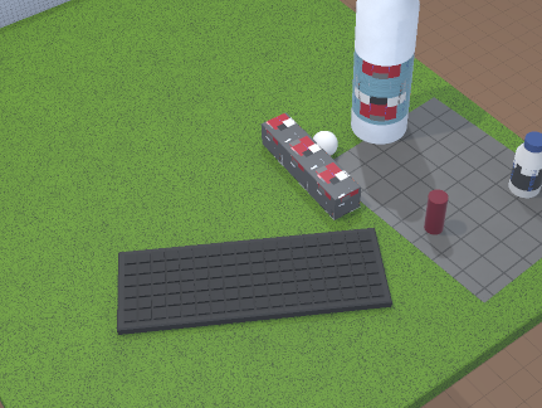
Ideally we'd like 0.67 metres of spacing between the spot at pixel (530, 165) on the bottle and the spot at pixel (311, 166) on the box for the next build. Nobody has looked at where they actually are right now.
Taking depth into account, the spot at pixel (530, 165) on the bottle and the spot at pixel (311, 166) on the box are 0.31 metres apart.
